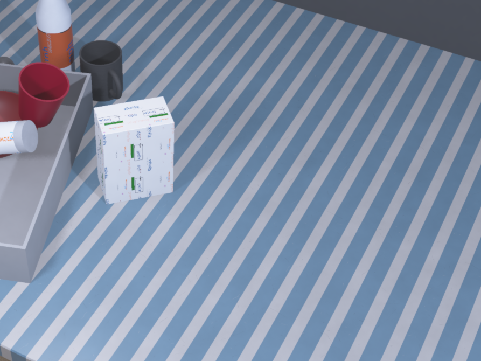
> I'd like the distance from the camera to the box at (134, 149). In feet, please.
About 4 ft.
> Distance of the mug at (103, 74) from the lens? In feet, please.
About 5 ft.
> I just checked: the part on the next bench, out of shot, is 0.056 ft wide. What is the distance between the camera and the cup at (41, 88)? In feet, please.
About 5 ft.
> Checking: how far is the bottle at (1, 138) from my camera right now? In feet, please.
About 5 ft.
